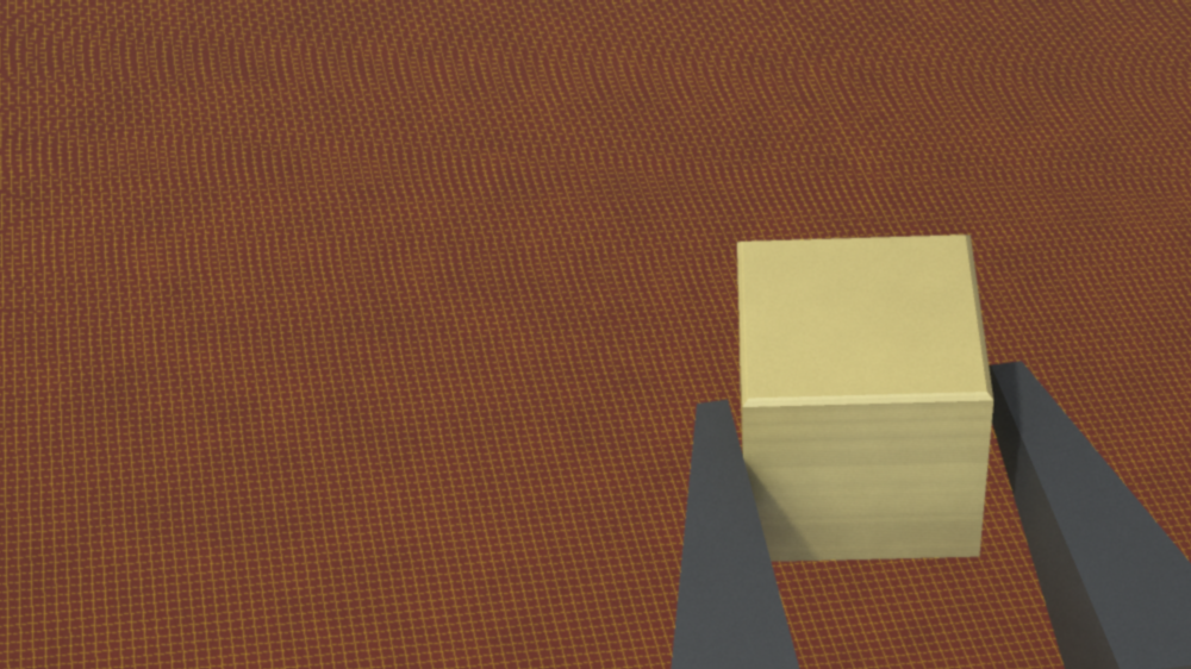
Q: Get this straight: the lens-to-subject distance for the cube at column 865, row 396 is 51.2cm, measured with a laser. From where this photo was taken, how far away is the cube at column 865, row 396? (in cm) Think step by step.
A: Distance = 51.2 cm, as given
No estimate is needed, so the answer is 51.2 cm.
